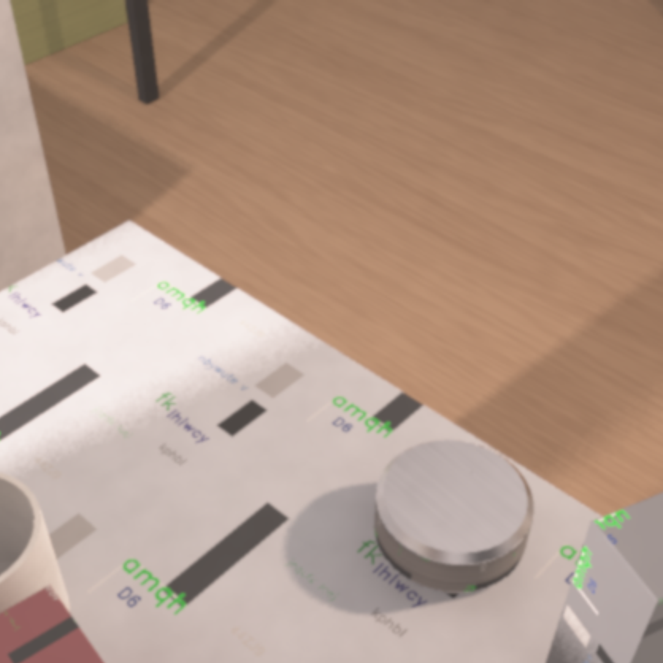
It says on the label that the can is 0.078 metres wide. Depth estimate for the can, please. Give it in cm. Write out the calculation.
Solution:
Actual span = 7.8 cm, as given
Opposite edges: (375, 497), (526, 534)
Span in the image = sqrt((526 - 375)**2 + (534 - 497)**2) = 155 px
Focal length ~ 990 px
Distance = focal length * actual span / span in the image = 990 * 7.8 / 155 = 49.8 cm
